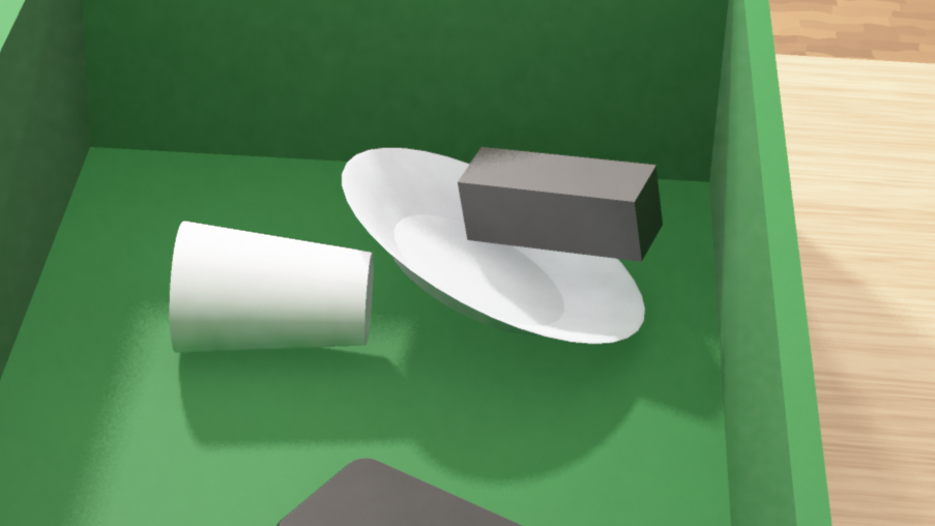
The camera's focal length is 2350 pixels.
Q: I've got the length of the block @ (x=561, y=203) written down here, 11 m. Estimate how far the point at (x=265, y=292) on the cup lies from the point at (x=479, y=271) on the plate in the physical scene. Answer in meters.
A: roughly 0.13 m
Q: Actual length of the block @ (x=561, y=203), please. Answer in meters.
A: About 0.11 m, going by the photo. Is 11 m a typo?
